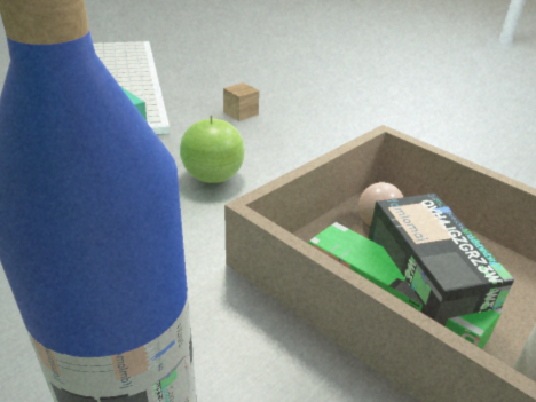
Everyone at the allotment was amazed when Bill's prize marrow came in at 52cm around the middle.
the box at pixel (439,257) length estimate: 14cm.
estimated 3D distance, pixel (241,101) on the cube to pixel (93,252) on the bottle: 62cm.
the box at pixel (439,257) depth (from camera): 46cm.
